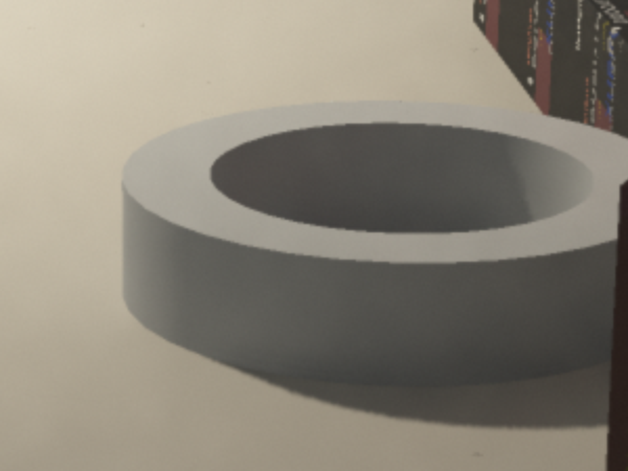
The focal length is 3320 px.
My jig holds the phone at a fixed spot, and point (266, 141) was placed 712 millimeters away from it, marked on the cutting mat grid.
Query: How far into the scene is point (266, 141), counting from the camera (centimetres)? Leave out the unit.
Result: 71.2
